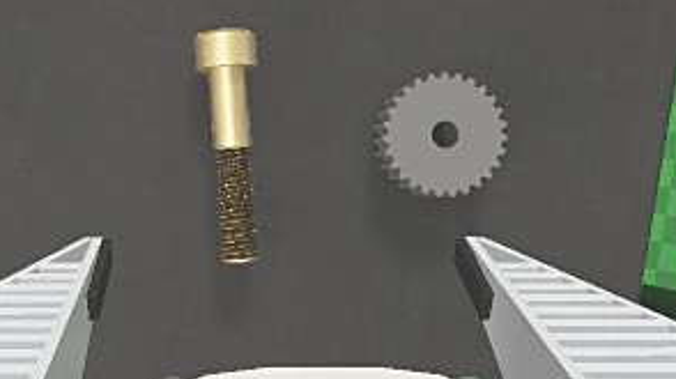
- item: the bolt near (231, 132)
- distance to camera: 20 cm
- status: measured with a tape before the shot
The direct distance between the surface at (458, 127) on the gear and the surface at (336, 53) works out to 4 cm.
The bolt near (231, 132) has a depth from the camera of 20 cm.
